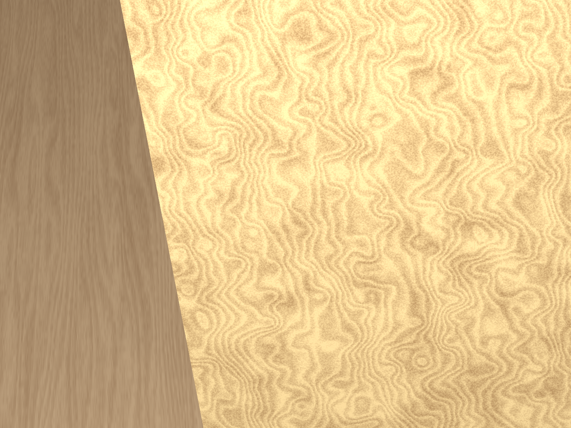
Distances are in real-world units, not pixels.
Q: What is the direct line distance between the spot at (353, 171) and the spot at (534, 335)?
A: roughly 9.9 centimeters
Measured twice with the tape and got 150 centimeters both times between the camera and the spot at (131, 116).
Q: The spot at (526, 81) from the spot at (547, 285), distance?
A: Straight line: 9.5 centimeters.
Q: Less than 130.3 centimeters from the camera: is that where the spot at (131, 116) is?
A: No
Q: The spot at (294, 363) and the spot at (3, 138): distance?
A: 79.1 centimeters
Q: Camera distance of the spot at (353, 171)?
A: That's 69.2 centimeters.
